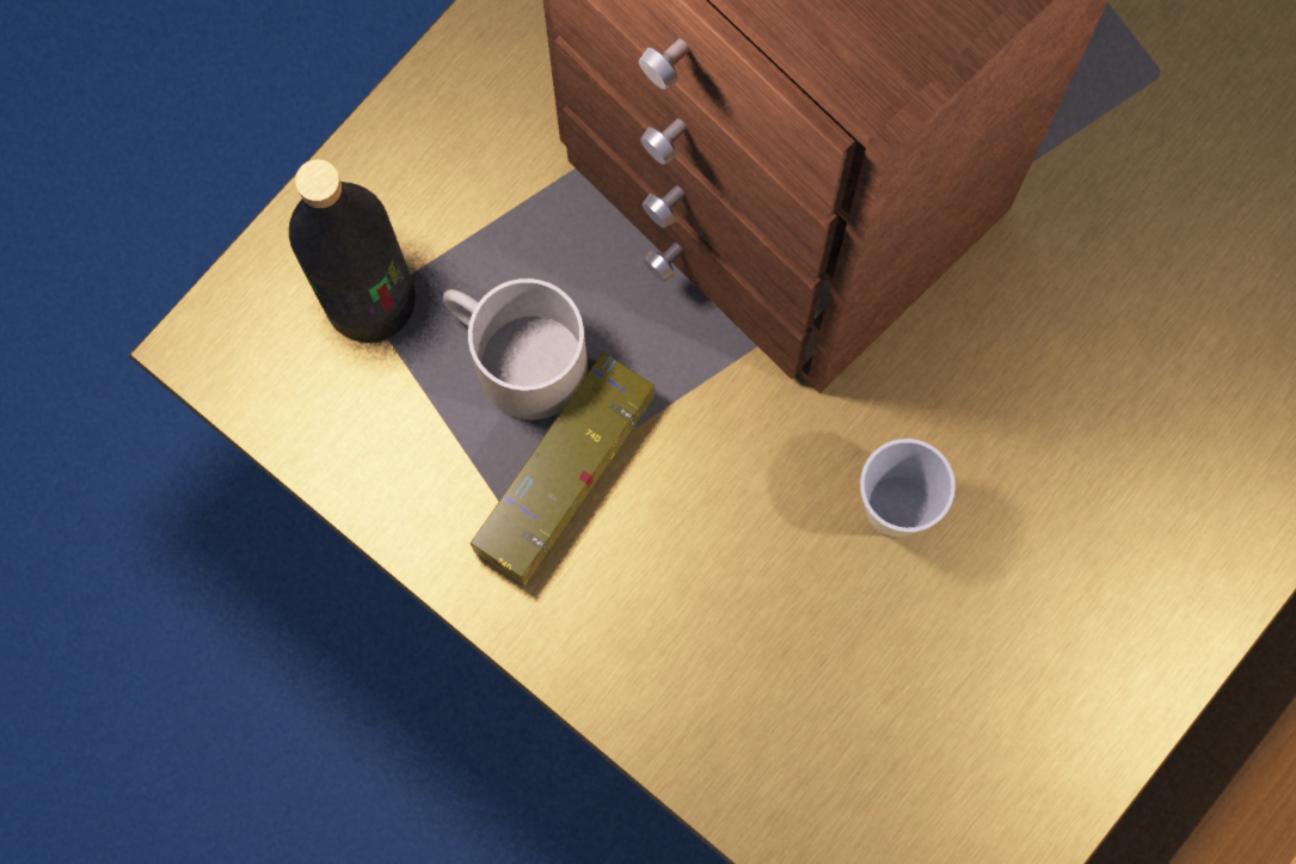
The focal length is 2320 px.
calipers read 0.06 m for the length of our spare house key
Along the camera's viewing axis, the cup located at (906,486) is 1.88 m out.
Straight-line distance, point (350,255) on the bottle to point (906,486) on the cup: 0.49 m.
